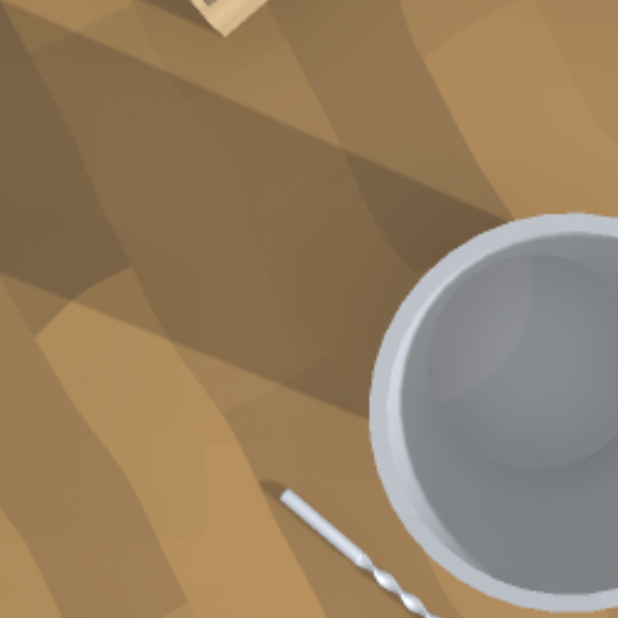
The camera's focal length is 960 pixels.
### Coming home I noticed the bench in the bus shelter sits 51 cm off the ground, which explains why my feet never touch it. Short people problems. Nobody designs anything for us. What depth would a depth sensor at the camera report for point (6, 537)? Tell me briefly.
The camera is 29.8 cm from point (6, 537).

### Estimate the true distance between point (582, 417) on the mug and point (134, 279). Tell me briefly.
Roughly 13.4 cm in a straight line.

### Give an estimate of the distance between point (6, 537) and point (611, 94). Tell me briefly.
approx 21.7 cm

